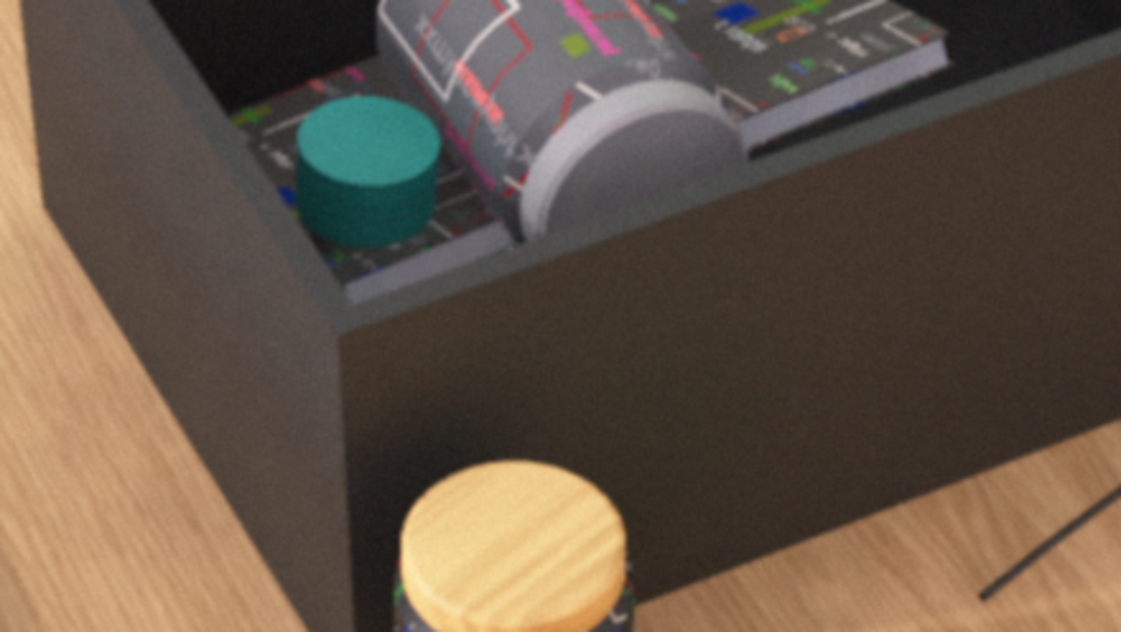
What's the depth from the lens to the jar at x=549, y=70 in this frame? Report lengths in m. 1.51 m
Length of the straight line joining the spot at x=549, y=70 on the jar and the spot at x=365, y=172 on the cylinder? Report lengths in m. 0.07 m
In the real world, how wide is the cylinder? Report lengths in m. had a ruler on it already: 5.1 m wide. It looks closer to 0.04 m, so I'd double-check that 5.1 m.
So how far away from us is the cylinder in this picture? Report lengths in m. 1.52 m
